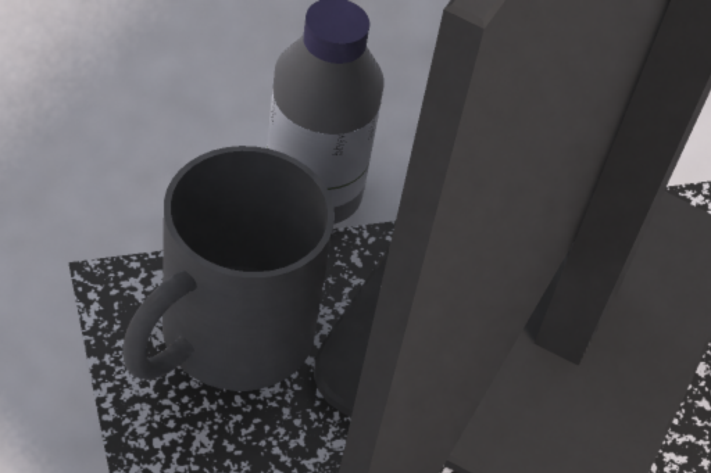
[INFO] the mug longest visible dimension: 0.115 m.
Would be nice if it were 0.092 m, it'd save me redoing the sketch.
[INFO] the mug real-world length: 0.115 m.
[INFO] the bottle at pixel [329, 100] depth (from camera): 0.664 m.
